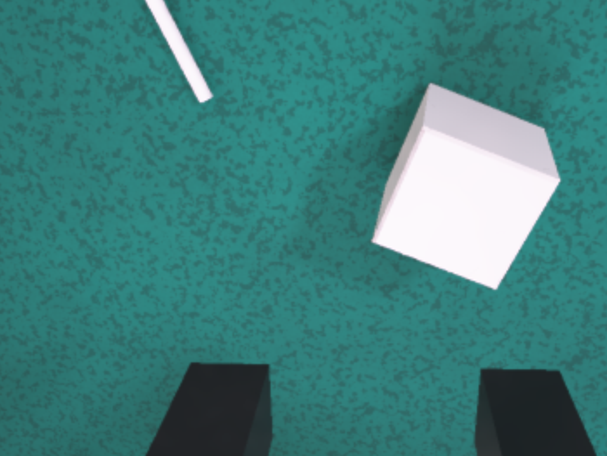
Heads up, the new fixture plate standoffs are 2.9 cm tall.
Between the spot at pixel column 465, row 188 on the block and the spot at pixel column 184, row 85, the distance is 7 cm.
